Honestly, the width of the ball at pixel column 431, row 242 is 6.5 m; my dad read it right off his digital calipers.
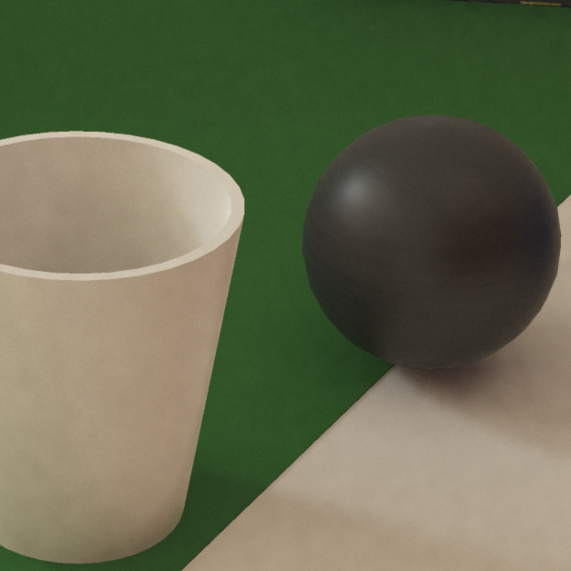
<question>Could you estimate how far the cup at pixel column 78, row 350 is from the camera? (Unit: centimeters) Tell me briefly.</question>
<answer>That's 47.7 centimetres.</answer>
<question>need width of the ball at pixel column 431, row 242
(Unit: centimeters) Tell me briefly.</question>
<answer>It looks closer to 6.5 centimetres, so I'd double-check that 6.5 m.</answer>
